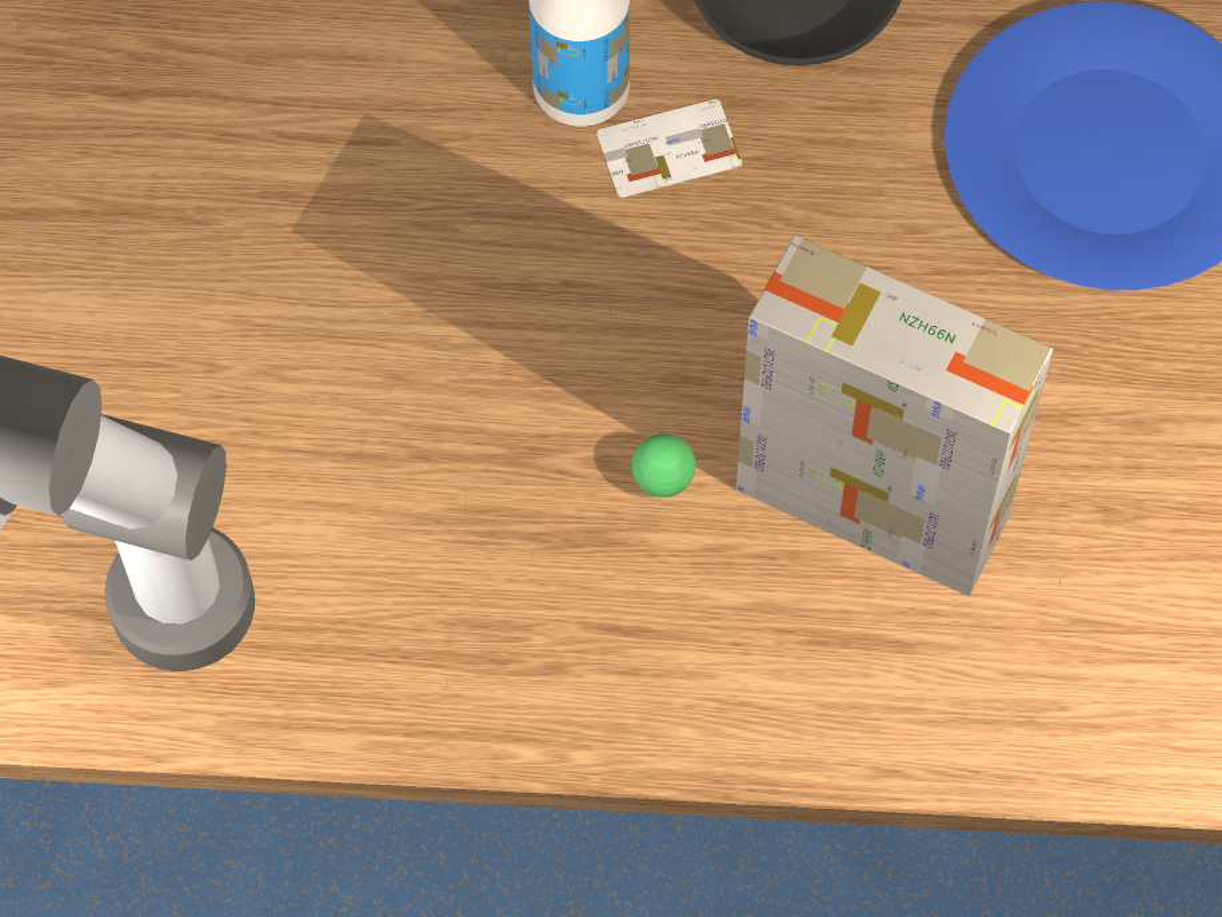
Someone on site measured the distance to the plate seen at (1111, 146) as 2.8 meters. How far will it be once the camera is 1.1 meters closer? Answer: 1.7 meters
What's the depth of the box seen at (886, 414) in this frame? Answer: about 2.41 meters
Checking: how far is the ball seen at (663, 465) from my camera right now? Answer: about 2.61 meters
